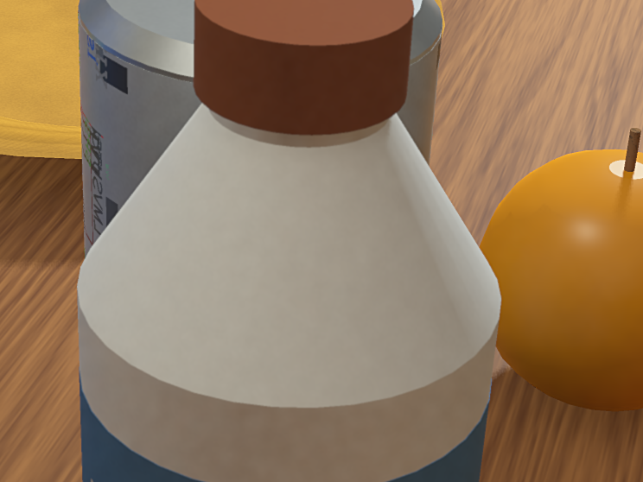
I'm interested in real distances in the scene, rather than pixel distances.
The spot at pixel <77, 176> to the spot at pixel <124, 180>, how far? approx. 19.9 cm
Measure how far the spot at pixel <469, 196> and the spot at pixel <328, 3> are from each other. approx. 27.1 cm
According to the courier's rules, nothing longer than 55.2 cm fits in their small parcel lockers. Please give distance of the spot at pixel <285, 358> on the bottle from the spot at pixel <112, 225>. approx. 4 cm
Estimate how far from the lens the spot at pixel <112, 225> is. approx. 25.1 cm
